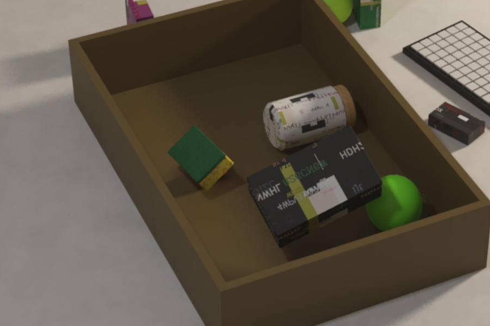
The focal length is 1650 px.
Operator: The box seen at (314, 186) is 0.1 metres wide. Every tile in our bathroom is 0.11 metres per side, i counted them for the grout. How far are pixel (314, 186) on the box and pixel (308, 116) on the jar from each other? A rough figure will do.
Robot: Around 0.2 metres.
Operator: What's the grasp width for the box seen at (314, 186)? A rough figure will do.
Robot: 0.1 metres.
